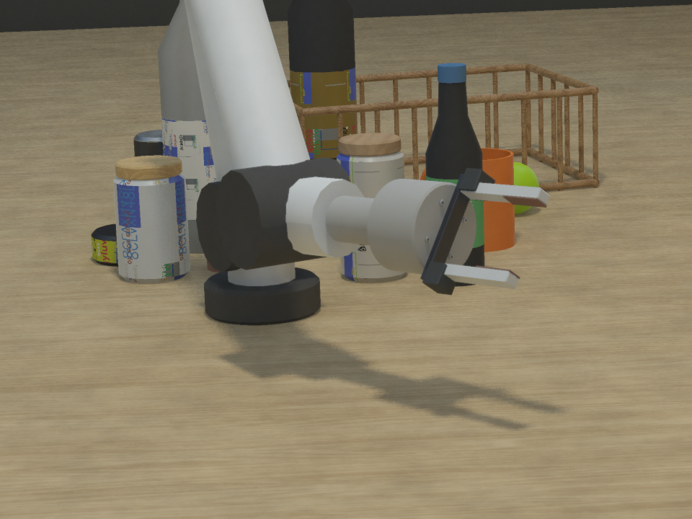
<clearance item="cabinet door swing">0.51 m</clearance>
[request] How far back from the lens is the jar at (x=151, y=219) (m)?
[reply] roughly 2.19 m
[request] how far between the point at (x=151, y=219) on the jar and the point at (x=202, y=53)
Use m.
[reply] roughly 0.23 m
